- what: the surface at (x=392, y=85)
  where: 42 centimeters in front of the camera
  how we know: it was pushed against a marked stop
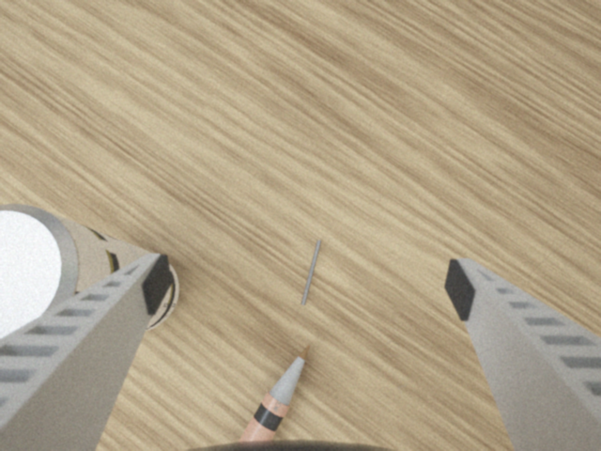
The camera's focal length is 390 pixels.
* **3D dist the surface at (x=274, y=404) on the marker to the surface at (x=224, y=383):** 5 centimeters
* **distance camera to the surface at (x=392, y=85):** 42 centimeters
